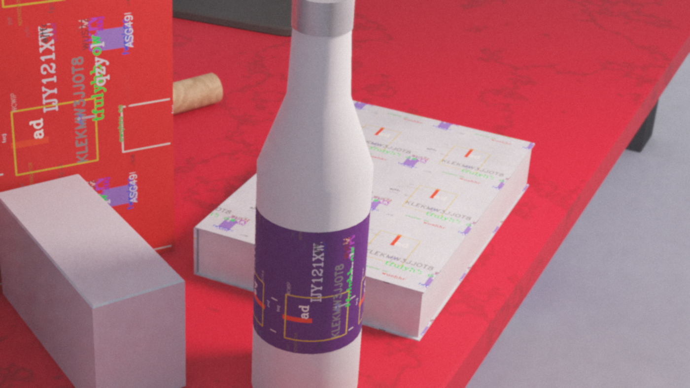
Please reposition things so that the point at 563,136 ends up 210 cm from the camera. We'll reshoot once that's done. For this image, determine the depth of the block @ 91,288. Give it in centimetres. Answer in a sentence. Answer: The block @ 91,288 sits 66 cm from the camera.
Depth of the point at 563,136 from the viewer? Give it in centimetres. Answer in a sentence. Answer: The camera sees the point at 563,136 at a depth of 101.8 cm.
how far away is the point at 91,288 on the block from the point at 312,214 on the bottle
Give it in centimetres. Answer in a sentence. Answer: In the real scene, the point at 312,214 on the bottle and the point at 91,288 on the block are separated by 12.5 cm, point to point.
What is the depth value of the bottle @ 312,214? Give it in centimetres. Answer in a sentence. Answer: The range from the camera to the bottle @ 312,214 is 63.1 cm.
